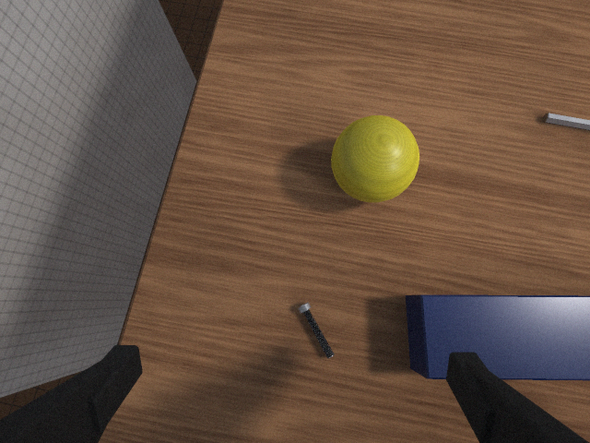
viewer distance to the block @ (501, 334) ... 134 mm.
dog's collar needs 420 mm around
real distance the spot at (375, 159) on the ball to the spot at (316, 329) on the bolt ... 80 mm.
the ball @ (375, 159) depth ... 135 mm.
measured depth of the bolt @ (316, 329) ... 152 mm.
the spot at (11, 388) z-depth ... 474 mm.
